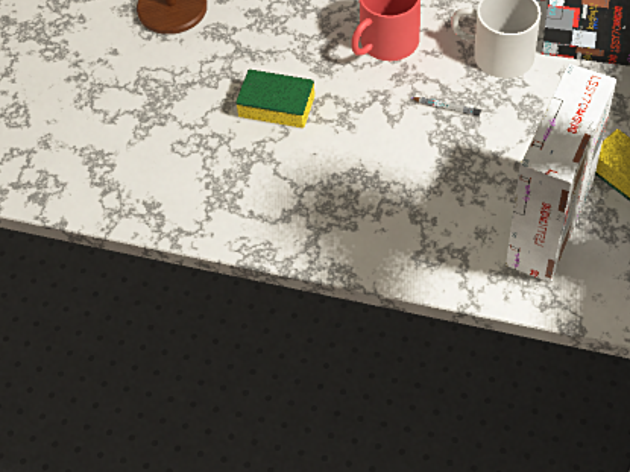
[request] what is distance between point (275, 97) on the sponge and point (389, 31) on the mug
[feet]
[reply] 0.6 feet
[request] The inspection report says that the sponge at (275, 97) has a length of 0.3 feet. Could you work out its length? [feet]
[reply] 0.3 feet
